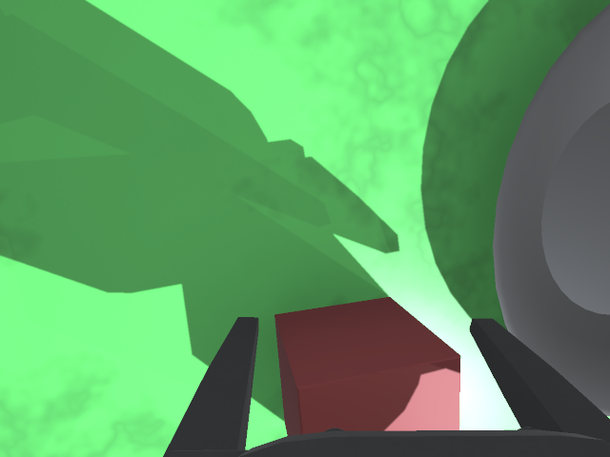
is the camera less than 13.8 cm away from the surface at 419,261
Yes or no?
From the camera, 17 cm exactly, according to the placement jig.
no
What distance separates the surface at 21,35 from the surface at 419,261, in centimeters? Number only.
17.7
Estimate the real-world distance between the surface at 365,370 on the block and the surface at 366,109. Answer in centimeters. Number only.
10.2
